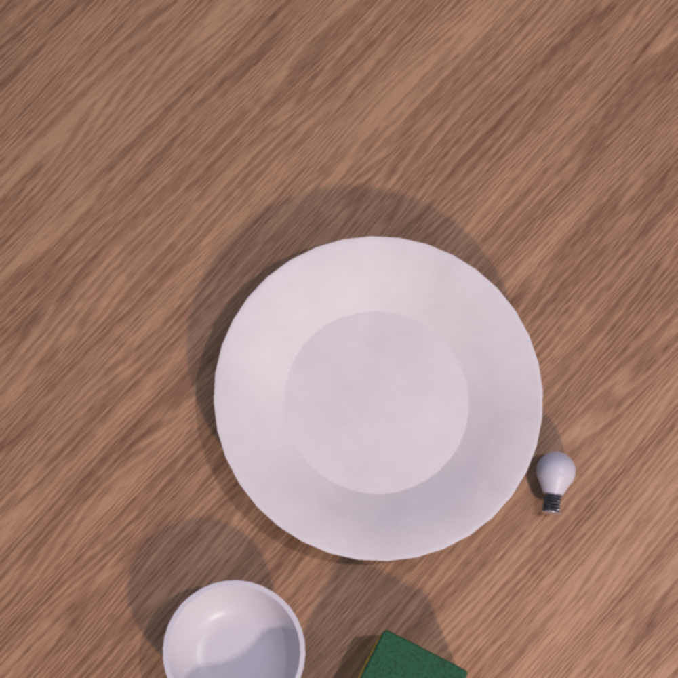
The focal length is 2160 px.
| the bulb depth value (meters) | 1.32 |
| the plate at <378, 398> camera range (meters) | 1.34 |
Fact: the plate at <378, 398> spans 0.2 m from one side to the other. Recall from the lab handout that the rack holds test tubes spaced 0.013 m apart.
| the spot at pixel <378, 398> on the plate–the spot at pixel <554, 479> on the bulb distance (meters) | 0.12 |
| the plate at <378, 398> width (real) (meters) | 0.2 |
